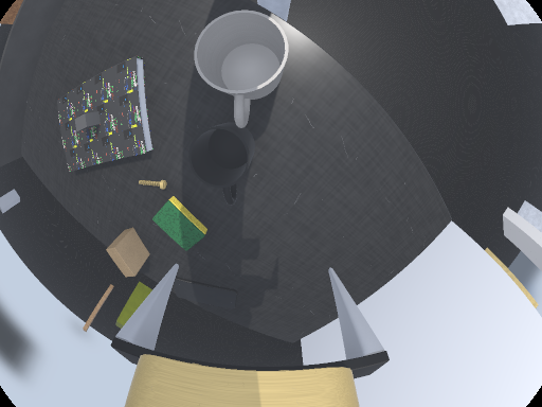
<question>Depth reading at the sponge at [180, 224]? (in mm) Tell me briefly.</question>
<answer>318 millimeters or so.</answer>
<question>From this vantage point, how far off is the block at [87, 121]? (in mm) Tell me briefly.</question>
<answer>Maybe 207 millimeters.</answer>
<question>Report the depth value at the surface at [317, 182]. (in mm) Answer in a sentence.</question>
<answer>I'd estimate 313 millimeters.</answer>
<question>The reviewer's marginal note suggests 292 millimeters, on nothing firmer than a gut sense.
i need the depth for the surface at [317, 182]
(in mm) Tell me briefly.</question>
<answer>About 313 millimeters from the camera.</answer>
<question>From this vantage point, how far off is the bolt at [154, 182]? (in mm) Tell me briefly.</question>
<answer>Roughly 301 millimeters from the viewpoint.</answer>
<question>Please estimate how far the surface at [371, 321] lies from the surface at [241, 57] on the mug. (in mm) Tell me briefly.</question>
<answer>Close to 638 millimeters.</answer>
